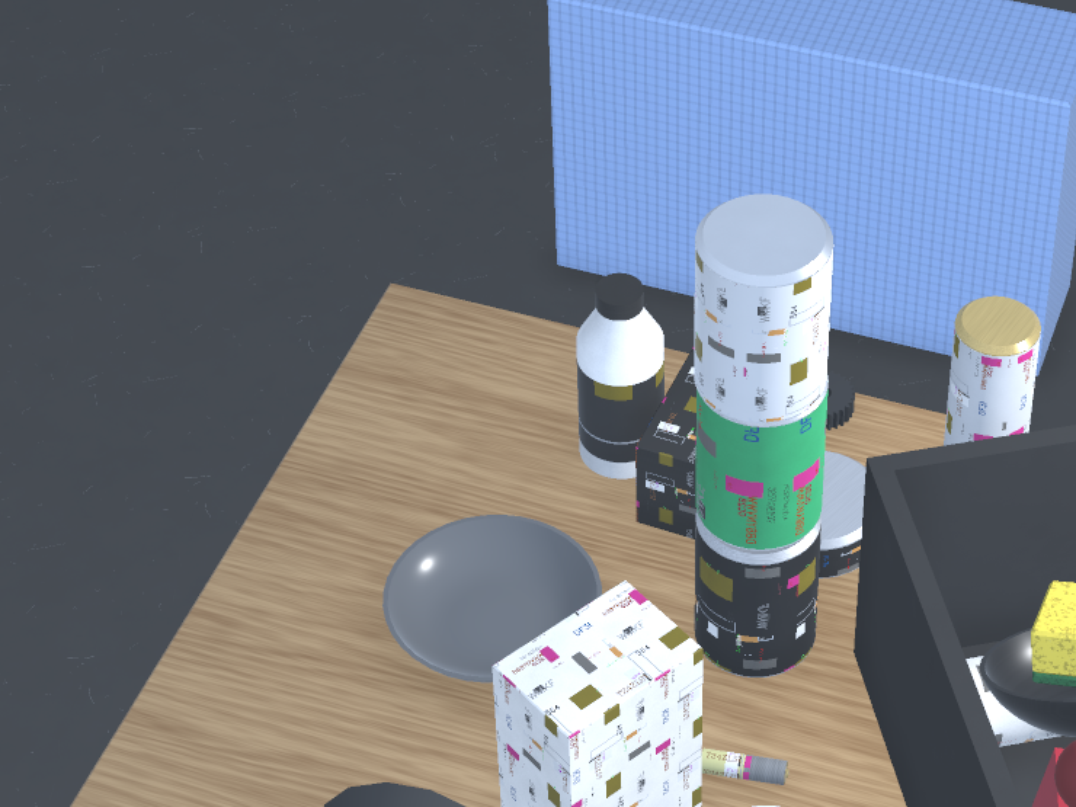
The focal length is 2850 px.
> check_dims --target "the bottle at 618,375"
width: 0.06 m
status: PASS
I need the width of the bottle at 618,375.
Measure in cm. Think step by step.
True size: about 6.0 cm (from the question)
Answer: 6.0 cm
